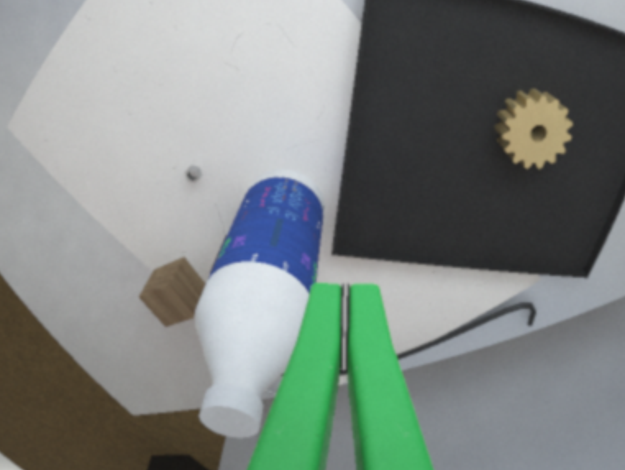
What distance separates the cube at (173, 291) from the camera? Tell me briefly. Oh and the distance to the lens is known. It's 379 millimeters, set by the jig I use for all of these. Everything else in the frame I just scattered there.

The camera depth at the cube at (173, 291) is 379 millimeters.

